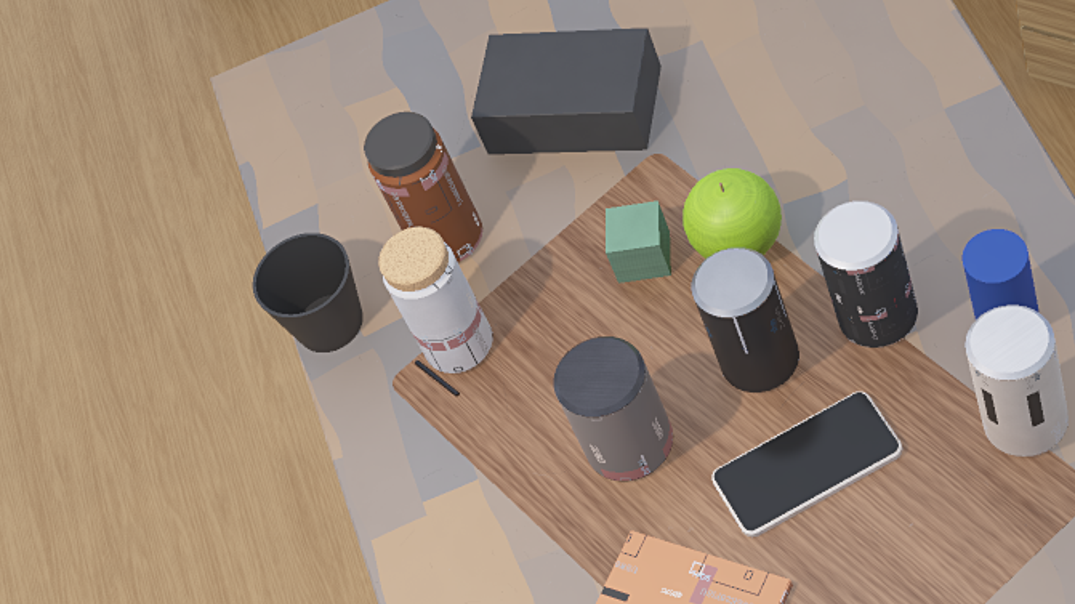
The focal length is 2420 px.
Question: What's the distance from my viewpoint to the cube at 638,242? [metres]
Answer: 2.04 m

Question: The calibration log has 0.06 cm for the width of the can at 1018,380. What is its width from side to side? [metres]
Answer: It looks closer to 0.06 m, so I'd double-check that 0.06 cm.

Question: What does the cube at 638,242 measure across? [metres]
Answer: 0.05 m

